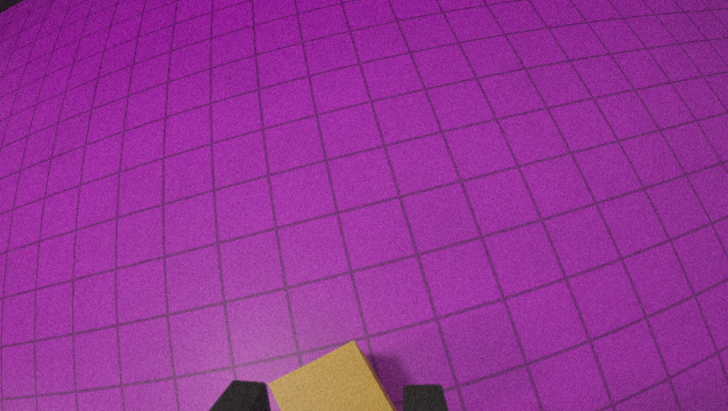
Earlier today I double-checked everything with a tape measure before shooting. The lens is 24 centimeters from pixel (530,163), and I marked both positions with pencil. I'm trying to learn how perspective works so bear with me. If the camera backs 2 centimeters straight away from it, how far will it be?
26 centimeters
